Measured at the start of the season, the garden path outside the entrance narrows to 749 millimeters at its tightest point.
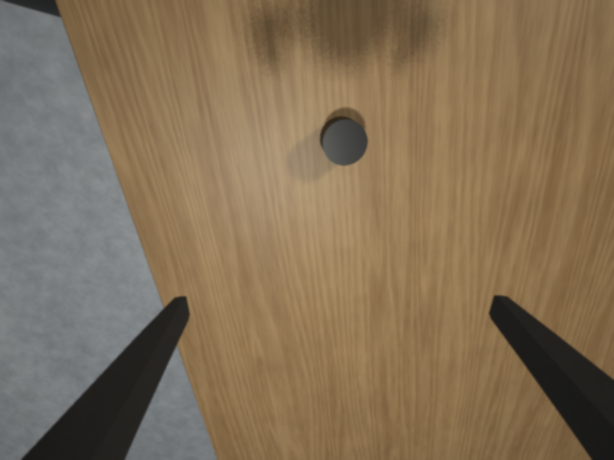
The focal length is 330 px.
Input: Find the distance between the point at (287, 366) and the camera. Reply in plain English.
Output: Estimated at 488 millimeters.
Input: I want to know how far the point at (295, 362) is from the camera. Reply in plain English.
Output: Around 486 millimeters.
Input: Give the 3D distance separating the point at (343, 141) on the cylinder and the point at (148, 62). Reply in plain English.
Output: Just about 204 millimeters.
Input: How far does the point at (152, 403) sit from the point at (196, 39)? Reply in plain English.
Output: Around 1963 millimeters.
